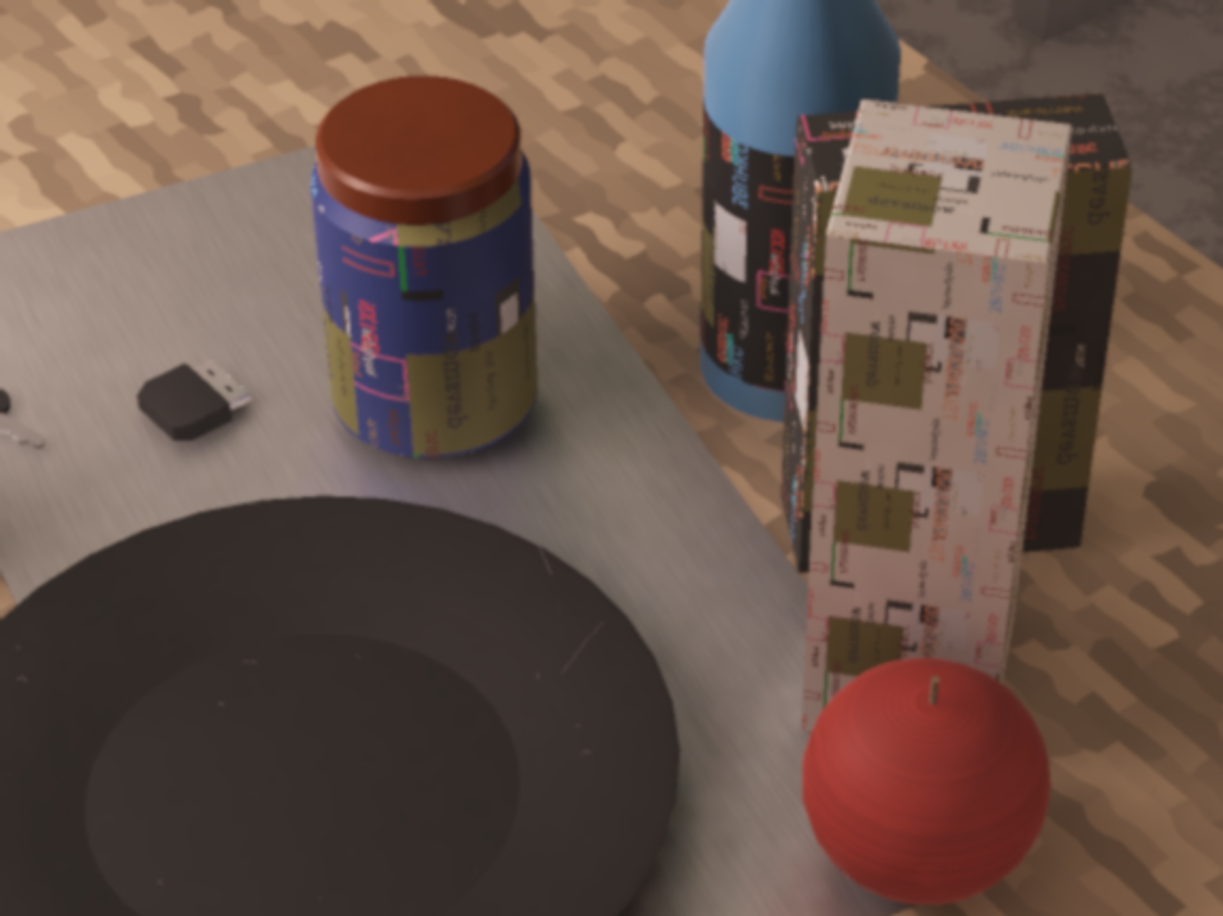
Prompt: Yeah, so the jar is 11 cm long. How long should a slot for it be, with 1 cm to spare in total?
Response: It works out to 12 cm.

